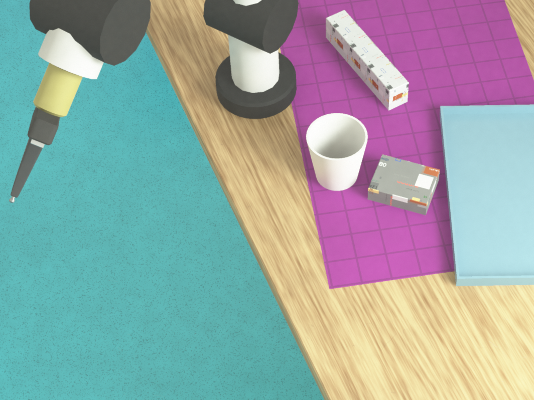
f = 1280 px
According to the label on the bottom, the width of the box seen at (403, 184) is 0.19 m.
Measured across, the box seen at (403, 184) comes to 0.19 m.
